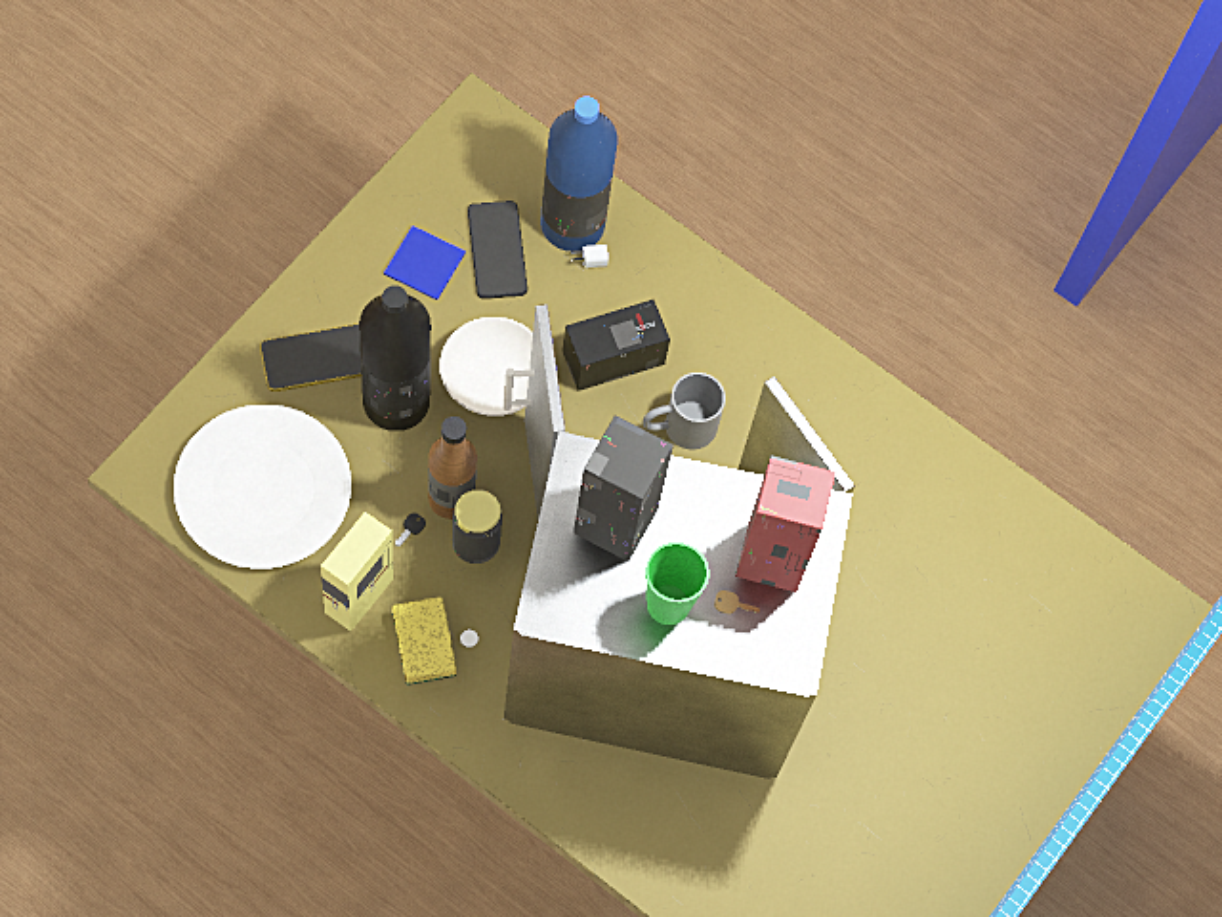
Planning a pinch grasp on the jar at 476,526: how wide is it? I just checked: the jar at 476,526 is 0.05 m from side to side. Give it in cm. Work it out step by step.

Real size ~ 5.0 cm (given)
There's nothing to calculate: the width is 5.0 cm.
